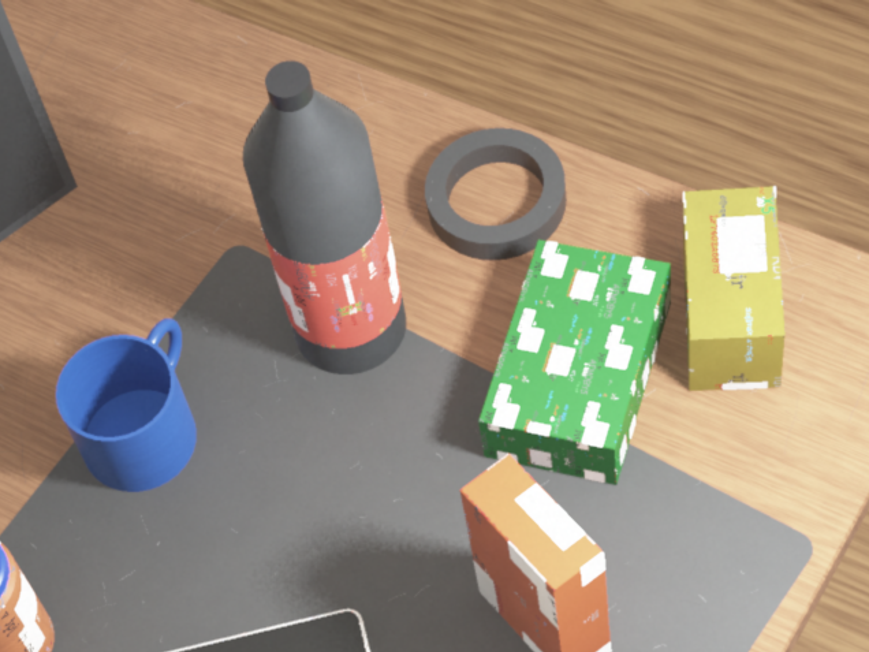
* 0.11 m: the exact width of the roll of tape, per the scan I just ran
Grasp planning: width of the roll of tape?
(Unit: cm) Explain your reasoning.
Physical size ≈ 11.0 cm (from the question)
Answer: 11.0 cm
